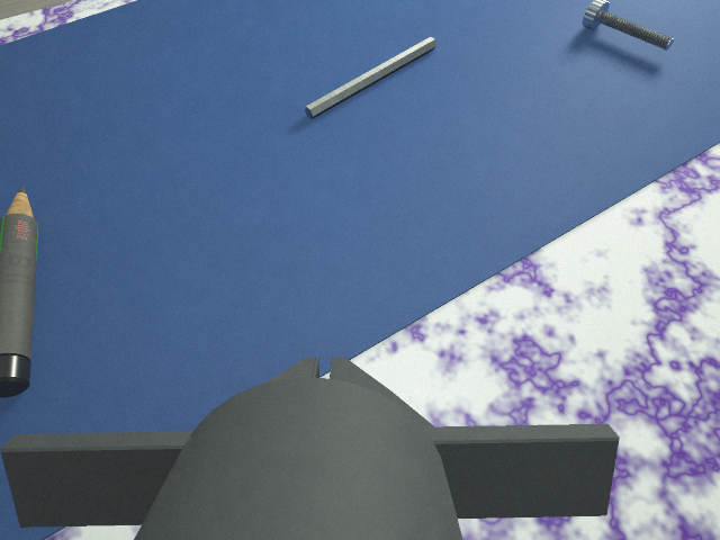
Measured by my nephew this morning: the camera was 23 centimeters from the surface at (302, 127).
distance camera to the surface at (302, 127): 23 centimeters
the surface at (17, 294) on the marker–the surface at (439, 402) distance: 15.3 centimeters
